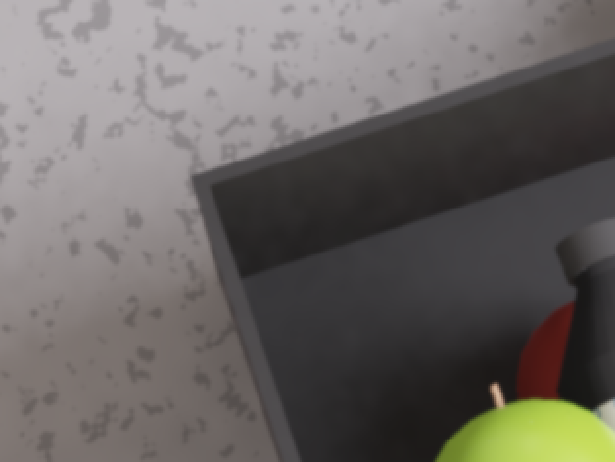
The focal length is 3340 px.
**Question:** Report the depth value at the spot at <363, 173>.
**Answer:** 1.169 metres, roughly.

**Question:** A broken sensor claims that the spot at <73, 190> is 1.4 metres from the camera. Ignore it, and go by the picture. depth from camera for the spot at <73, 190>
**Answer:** The spot at <73, 190> sits about 1.289 metres away.

